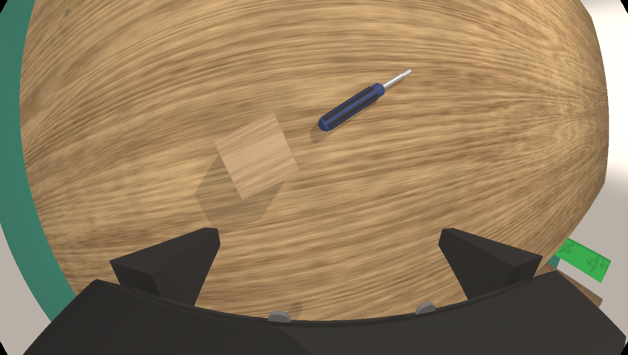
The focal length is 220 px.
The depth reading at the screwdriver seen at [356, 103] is 16.1 cm.
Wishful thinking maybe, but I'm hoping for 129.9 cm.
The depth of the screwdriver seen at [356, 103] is 16.1 cm.
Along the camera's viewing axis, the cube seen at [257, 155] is 13.1 cm out.
